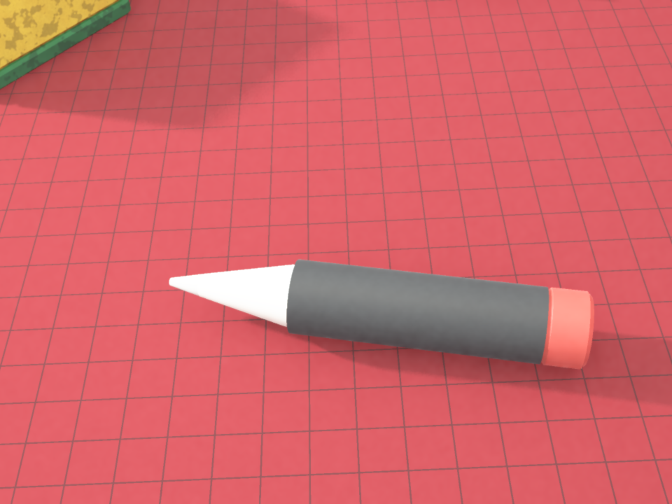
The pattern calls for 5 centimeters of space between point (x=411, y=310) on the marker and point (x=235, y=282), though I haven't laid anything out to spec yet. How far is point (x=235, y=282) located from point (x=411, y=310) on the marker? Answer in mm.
44
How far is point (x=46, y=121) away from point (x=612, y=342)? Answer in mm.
187
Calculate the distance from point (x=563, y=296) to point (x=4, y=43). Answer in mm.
198
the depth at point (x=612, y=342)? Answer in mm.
213
